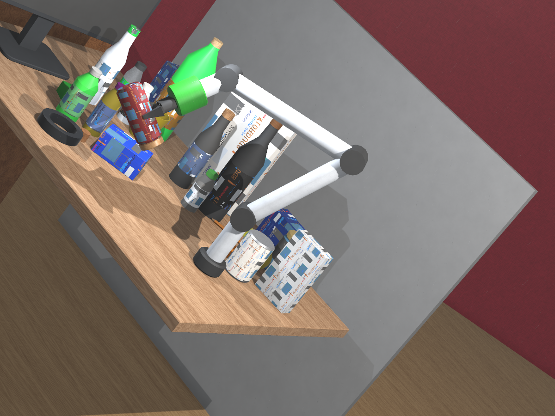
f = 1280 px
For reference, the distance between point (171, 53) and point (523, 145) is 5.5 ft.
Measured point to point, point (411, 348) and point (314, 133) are 8.9 ft apart.
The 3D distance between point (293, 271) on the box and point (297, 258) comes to 0.1 ft.
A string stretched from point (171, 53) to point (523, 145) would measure 5.5 ft.
